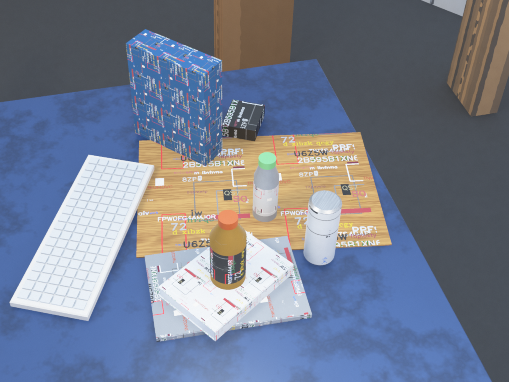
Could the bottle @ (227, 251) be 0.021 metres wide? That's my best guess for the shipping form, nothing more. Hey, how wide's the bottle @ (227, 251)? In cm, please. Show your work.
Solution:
Distance from the camera ≈ 119.8 cm
Opposite edges: (209, 249), (246, 249)
Apparent span = 246 - 209 = 37 px
Focal length ≈ 780 px
True span = distance from the camera · apparent span / focal length = 119.8 · 37 / 780 = 5.7 cm
